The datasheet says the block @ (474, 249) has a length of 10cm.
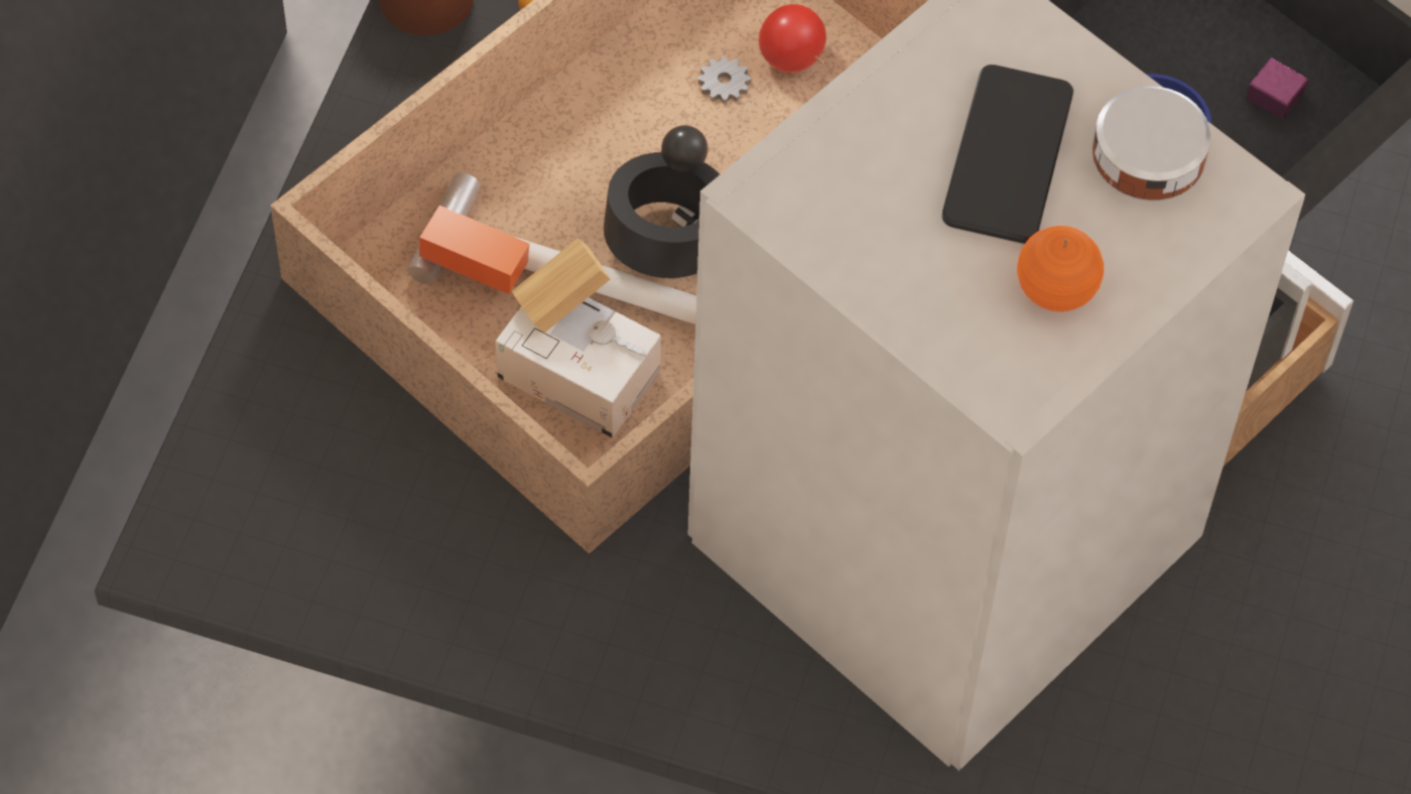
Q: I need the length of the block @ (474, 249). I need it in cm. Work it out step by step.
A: Actual size ≈ 10.0 cm (as stated)
No estimate is needed, so the answer is 10.0 cm.
